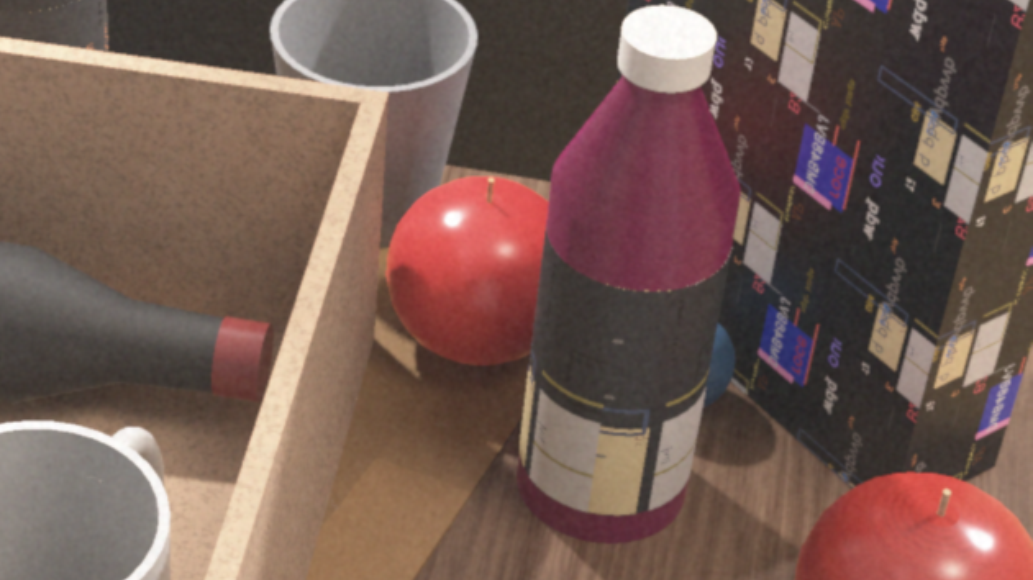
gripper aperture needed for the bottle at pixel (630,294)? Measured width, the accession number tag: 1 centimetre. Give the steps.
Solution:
Distance ≈ 80.8 cm
Edge pixels: (542, 258), (722, 290)
Span in pixels = √((722 − 542)² + (290 − 258)²) = 183 px
Focal length ≈ 2370 px
Physical span = distance × span in pixels ÷ focal length = 80.8 × 183 ÷ 2370 = 6.2 cm
